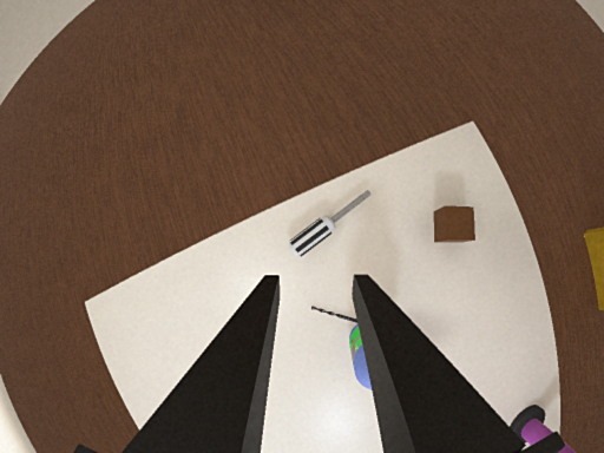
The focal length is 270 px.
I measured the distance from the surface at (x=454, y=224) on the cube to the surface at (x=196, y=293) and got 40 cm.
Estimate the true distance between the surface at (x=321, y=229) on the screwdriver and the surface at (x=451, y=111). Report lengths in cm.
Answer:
128.7
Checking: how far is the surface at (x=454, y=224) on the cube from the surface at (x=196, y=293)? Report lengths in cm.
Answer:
40
